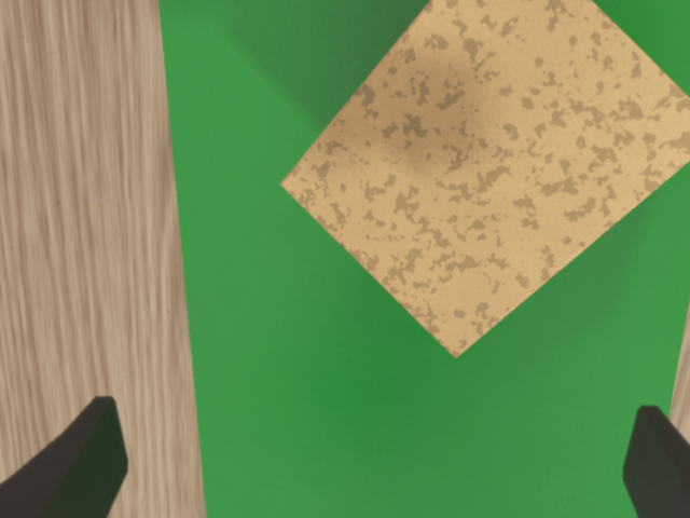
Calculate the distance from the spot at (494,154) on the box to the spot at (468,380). Around 0.151 m
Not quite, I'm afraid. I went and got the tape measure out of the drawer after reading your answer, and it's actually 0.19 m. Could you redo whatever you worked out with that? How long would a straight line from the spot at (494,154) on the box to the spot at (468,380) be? 0.19 m
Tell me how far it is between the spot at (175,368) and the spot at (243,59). Around 0.205 m
